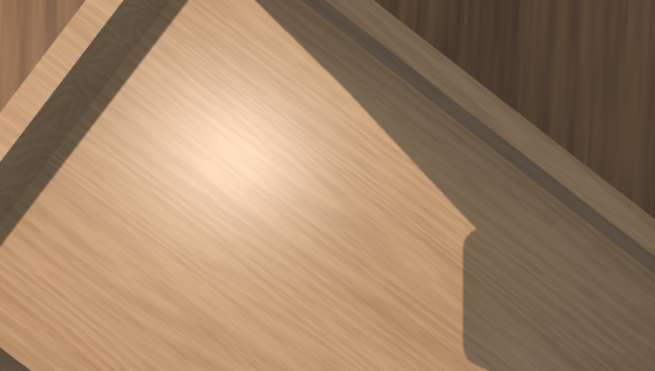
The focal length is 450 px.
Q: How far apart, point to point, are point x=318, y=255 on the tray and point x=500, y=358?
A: Around 2.4 inches.
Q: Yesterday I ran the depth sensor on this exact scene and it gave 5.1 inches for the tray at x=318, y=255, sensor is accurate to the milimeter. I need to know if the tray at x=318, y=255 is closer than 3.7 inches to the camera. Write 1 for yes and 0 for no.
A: 0
